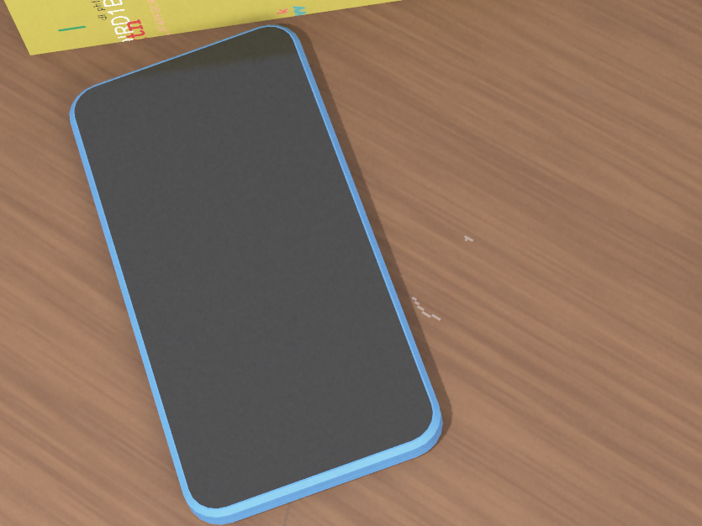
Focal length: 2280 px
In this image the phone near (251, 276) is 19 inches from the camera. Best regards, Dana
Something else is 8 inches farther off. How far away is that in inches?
27 inches
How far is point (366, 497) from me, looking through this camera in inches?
about 18 inches
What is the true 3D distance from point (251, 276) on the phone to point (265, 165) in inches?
about 1 inch
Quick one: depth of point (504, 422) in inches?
about 18 inches
